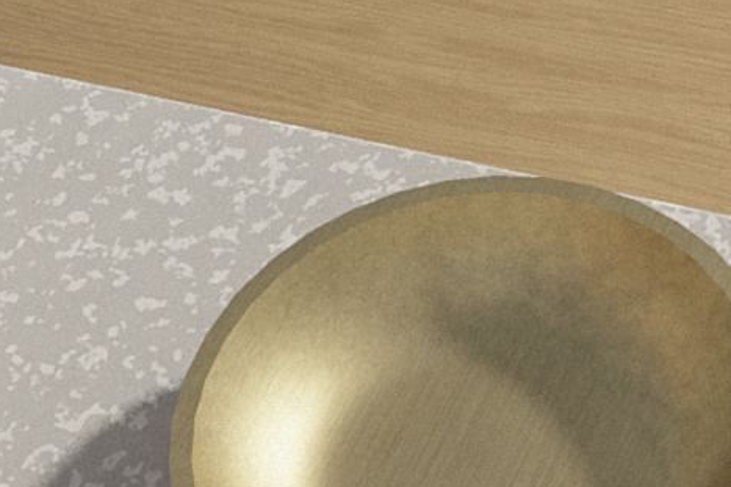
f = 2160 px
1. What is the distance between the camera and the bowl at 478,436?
28.8 cm
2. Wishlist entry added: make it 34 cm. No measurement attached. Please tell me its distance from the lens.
28.8 cm
